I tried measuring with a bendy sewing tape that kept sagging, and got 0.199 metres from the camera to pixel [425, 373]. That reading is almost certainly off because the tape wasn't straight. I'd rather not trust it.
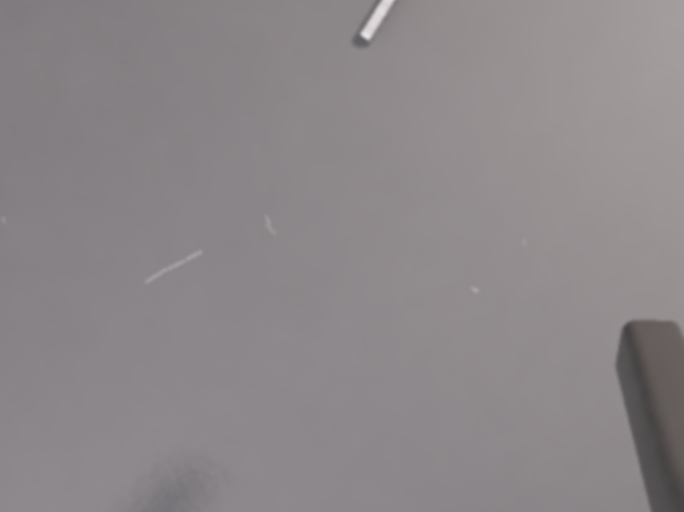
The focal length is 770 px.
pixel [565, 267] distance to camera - 0.22 metres.
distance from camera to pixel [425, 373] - 0.226 metres.
